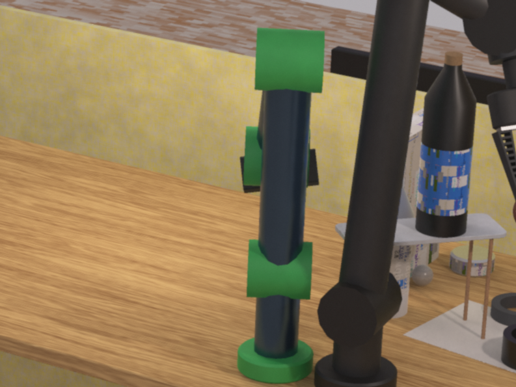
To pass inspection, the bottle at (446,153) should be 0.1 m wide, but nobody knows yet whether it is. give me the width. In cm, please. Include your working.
Distance ~ 345.7 cm
Edges: (421, 142), (472, 146)
Size in the image = sqrt((472 - 421)**2 + (146 - 142)**2) = 51 px
Focal length ~ 2060 px
Physical size = distance * size in the image / focal length = 345.7 * 51 / 2060 = 8.6 cm
